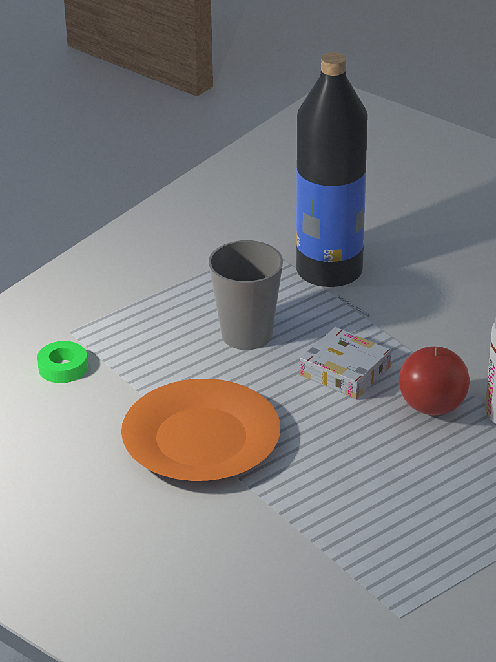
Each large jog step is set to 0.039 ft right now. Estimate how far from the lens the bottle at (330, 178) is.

The camera is 7.4 ft from the bottle at (330, 178).

